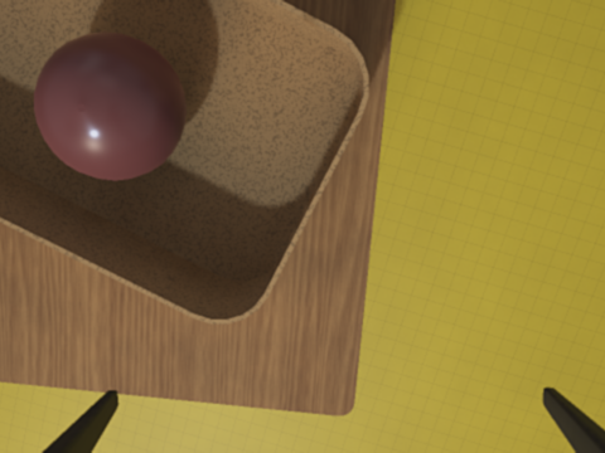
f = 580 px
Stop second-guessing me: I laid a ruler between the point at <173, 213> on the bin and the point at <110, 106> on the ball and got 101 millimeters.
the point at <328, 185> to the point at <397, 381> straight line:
139 millimeters
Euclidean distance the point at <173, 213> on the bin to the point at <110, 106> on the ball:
101 millimeters
